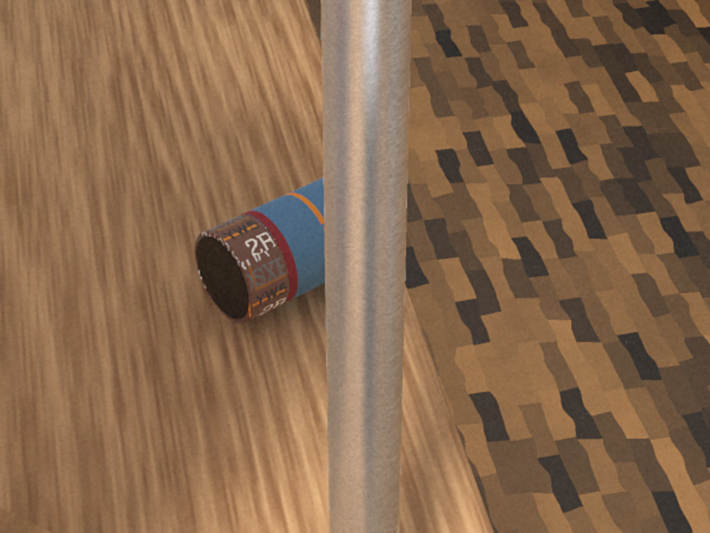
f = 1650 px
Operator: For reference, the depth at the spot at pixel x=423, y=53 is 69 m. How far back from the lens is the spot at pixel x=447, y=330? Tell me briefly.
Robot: I'd say 54.6 in.
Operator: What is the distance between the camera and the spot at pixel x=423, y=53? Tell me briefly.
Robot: About 68.6 in, going by the photo. Is 69 m a typo?
